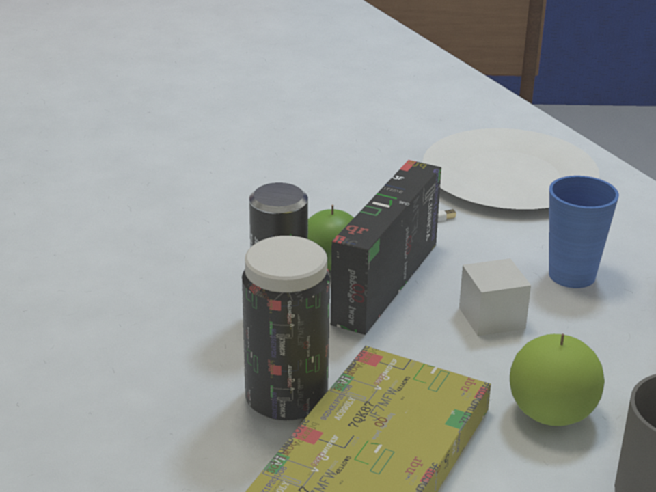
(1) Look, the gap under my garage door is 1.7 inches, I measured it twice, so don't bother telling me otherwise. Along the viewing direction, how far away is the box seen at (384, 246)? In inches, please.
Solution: The depth is 43.6 inches.
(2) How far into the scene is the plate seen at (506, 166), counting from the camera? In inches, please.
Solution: Depth: 55.5 inches.
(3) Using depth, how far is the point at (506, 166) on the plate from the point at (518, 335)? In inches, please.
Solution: I get 13.3 inches.
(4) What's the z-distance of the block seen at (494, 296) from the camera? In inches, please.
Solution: The block seen at (494, 296) sits about 43.4 inches away.
